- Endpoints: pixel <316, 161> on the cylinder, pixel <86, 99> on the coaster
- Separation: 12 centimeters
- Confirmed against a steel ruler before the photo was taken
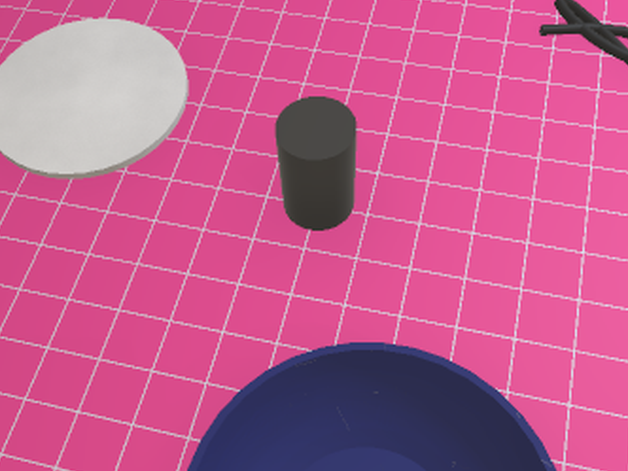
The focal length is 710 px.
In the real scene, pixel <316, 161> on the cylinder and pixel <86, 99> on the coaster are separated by 12 centimeters, point to point.
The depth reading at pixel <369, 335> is 23.8 centimeters.
